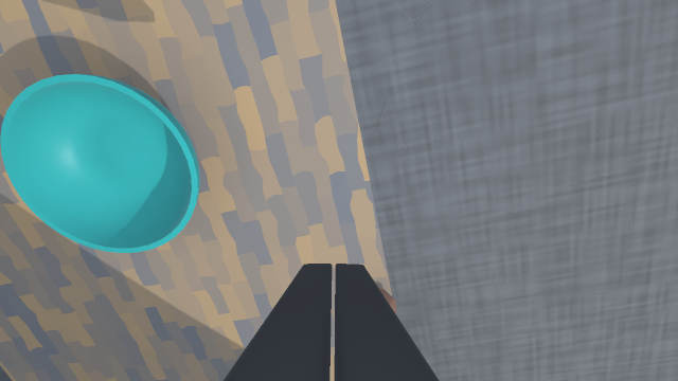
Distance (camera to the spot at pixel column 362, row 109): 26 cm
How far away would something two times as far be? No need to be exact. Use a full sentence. That comes to 52 cm.
